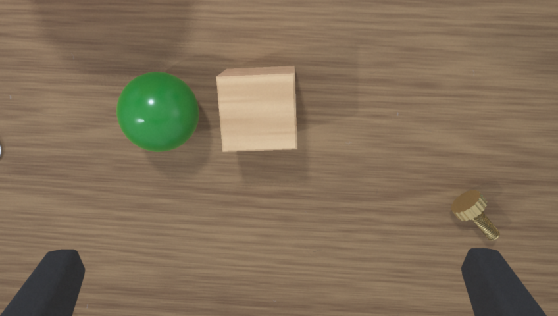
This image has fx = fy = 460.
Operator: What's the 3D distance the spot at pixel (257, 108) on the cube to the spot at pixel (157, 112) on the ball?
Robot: Approximately 49mm
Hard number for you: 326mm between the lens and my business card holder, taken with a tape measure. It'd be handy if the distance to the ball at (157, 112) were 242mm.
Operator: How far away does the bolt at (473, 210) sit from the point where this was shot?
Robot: Approximately 259mm
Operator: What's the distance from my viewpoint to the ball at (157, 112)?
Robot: Approximately 225mm
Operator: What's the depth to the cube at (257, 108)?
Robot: Approximately 226mm
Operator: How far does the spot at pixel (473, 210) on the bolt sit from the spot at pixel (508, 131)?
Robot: Approximately 51mm
